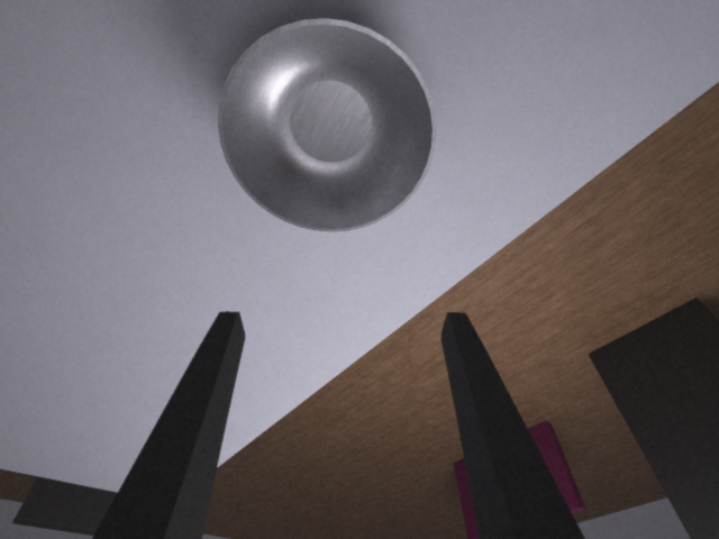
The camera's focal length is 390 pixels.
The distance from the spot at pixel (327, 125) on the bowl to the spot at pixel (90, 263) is 299 millimetres.
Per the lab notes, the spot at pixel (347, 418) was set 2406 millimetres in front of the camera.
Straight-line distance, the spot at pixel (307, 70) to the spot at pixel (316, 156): 68 millimetres.
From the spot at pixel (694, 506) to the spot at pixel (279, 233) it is 1907 millimetres.
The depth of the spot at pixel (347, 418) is 2406 millimetres.
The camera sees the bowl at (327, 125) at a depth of 314 millimetres.
